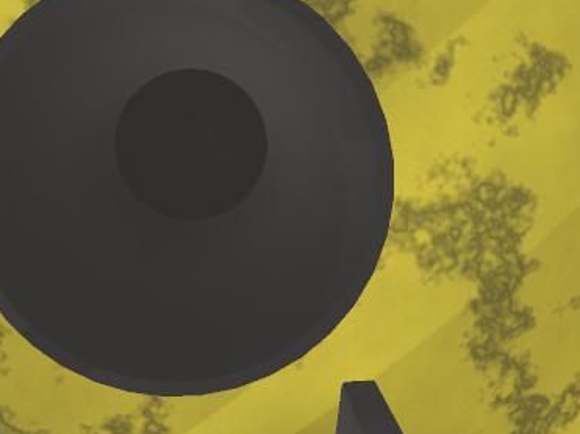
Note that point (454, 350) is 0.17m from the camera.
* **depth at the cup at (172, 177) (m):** 0.144
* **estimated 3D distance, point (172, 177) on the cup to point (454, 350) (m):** 0.103
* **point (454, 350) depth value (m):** 0.17
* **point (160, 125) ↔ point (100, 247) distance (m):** 0.043
